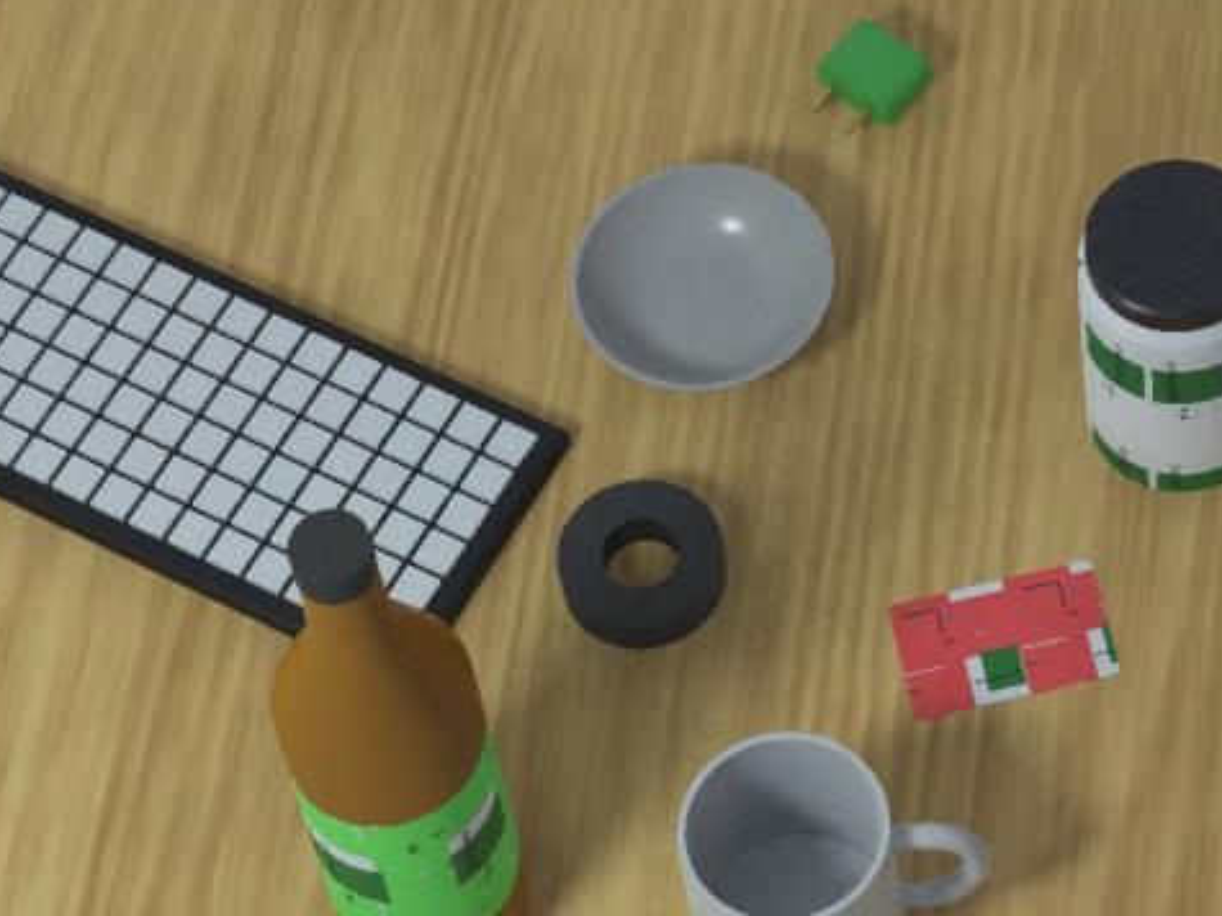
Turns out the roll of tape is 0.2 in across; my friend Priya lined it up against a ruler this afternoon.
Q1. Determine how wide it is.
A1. That 0.2 in doesn't fit this picture. I'd estimate 0.2 feet.

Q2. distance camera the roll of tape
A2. 7.7 feet

